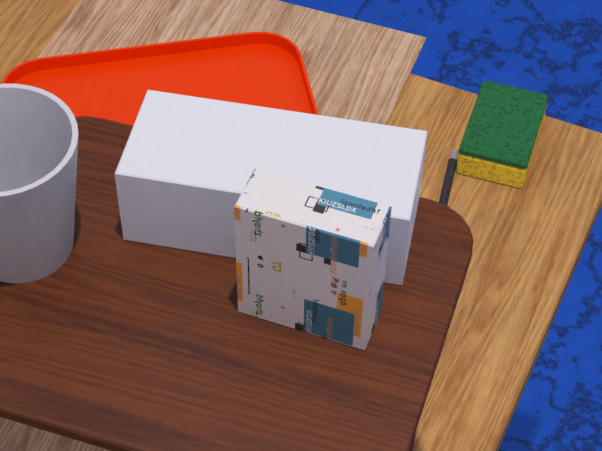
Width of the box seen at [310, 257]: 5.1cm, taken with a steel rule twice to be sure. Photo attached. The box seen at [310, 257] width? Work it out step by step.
Actual span ≈ 5.1 cm (from the question)
No estimate is needed, so the answer is 5.1 cm.
